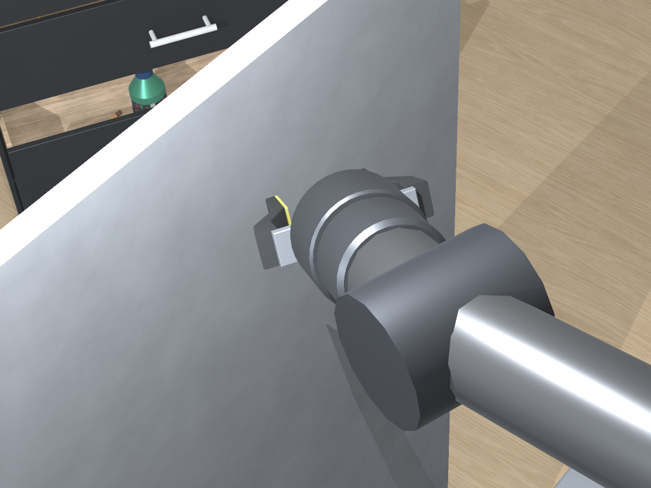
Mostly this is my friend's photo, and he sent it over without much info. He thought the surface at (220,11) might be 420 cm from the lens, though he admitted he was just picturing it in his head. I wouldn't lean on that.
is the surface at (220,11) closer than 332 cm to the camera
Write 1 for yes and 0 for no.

1

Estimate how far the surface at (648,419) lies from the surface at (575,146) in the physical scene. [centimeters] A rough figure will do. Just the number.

211

